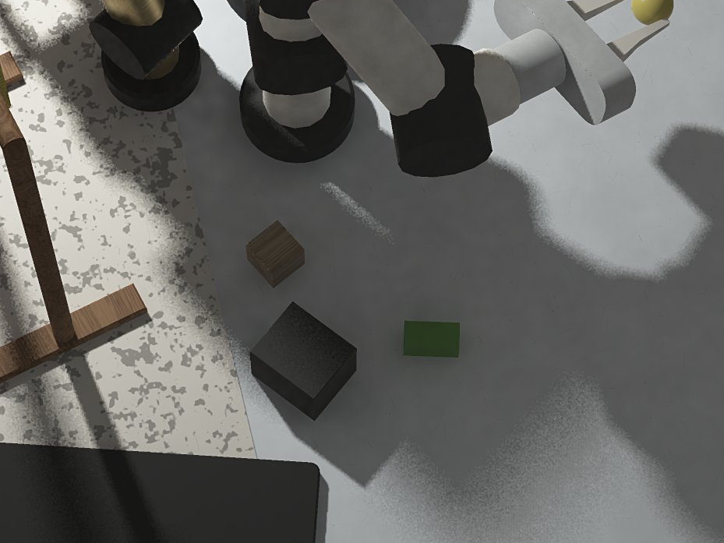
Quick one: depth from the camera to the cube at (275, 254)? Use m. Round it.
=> around 2.7 m
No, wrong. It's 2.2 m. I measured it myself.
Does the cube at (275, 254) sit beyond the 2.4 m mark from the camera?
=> no
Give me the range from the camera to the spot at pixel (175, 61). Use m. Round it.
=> around 2.3 m
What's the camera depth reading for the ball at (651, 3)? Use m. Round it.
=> around 2.2 m
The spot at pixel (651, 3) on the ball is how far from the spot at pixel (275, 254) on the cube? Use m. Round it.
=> around 0.3 m
